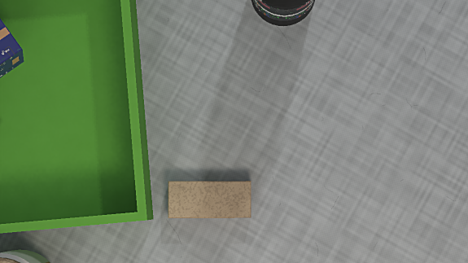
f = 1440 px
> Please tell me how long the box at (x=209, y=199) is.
The longest visible dimension of the box at (x=209, y=199) is 0.07 metres.
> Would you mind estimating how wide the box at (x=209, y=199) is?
The span of the box at (x=209, y=199) from edge to edge is 0.03 metres.
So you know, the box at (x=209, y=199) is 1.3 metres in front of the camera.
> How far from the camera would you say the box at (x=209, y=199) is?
Seen from the camera, the box at (x=209, y=199) lies at a depth of 1.3 metres.
